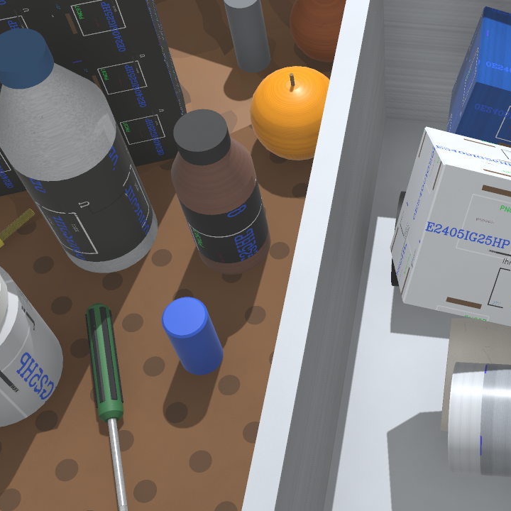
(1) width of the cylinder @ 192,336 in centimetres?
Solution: 2.6
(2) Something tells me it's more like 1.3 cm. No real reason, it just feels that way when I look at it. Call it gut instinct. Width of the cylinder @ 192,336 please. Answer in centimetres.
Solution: 2.6
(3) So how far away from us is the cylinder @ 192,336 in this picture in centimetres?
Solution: 52.1
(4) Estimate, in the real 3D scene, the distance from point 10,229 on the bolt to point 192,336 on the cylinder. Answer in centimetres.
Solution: 18.3
